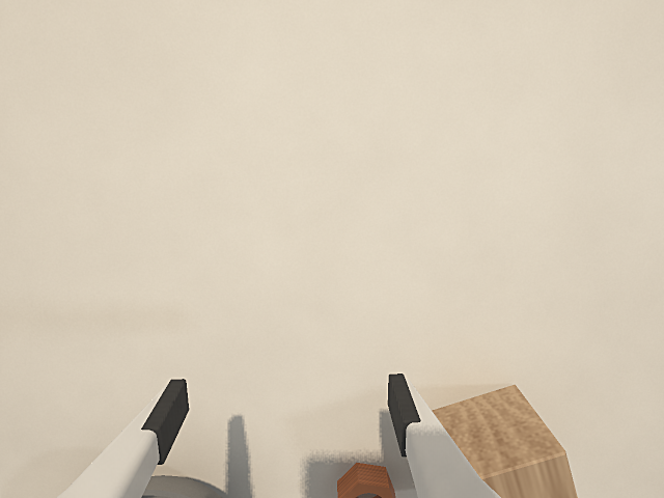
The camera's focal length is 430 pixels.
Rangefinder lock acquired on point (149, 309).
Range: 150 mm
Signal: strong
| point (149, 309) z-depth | 150 mm |
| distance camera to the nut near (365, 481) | 158 mm |
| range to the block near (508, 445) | 133 mm |
